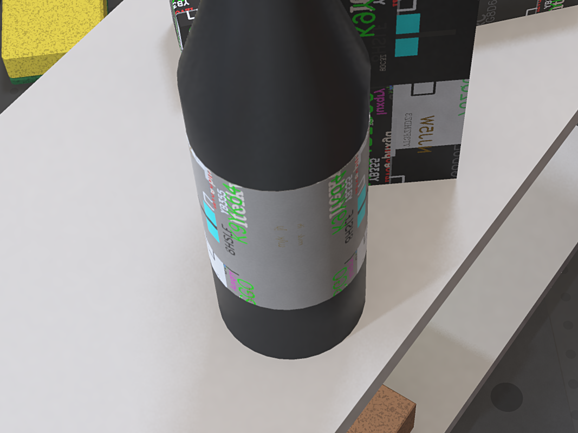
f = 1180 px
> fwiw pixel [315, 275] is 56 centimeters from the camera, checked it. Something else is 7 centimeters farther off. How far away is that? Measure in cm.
63
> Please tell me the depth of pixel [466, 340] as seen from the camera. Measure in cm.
92
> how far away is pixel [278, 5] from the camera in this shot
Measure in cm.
43
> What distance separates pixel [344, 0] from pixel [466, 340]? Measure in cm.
43
